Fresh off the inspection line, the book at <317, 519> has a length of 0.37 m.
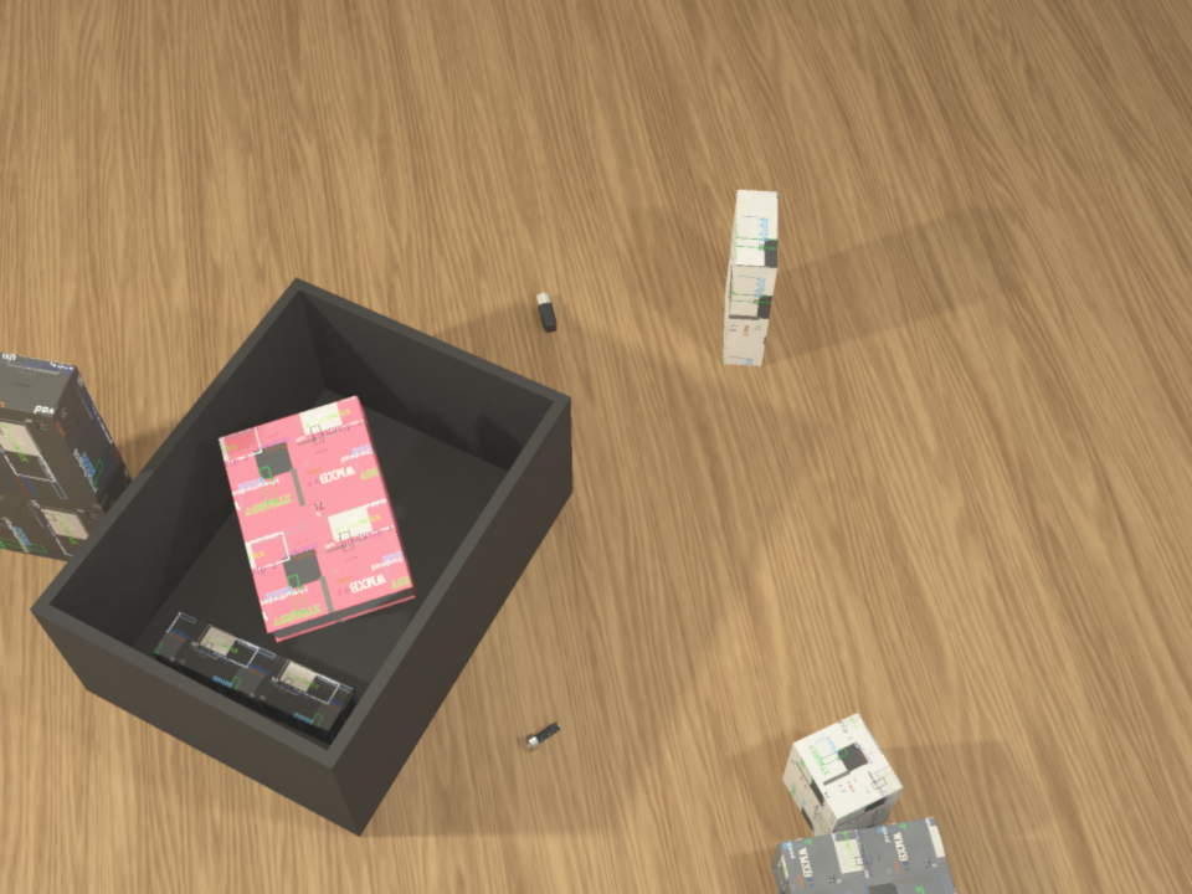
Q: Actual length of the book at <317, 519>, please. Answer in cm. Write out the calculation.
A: True span = 37.0 cm (from the question)
So the length is 37.0 cm.
